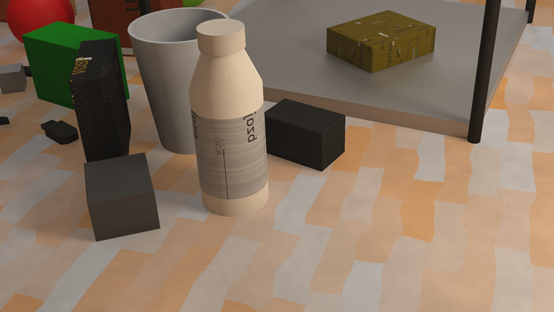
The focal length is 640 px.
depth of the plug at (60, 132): 54.2 cm.
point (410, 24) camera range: 63.9 cm.
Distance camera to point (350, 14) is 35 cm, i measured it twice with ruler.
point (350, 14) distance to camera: 35 cm.
